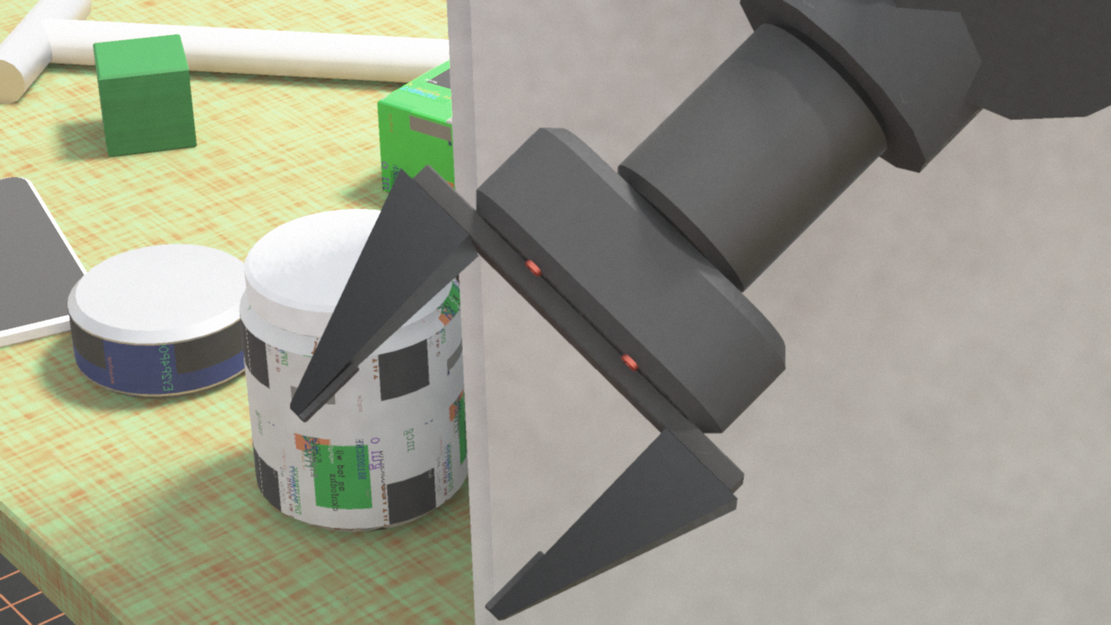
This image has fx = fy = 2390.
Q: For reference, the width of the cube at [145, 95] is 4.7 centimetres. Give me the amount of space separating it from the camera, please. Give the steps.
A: Actual span ≈ 4.7 cm (as stated)
Edge pixels: (100, 100), (190, 89)
Apparent span = √((190 - 100)² + (100 - 89)²) = 91 px
Depth = focal length × actual span / apparent span = 2390 × 4.7 / 91 = 123.4 cm
